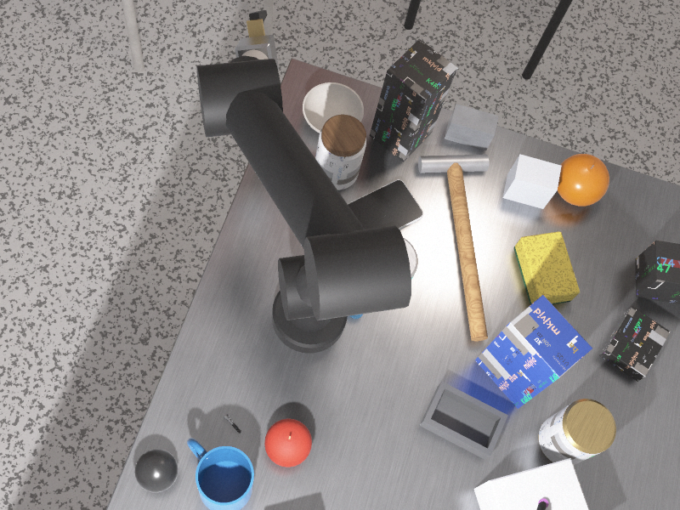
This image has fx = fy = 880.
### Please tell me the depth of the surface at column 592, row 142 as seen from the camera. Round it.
~100 in

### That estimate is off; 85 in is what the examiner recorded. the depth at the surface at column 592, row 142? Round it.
85 in

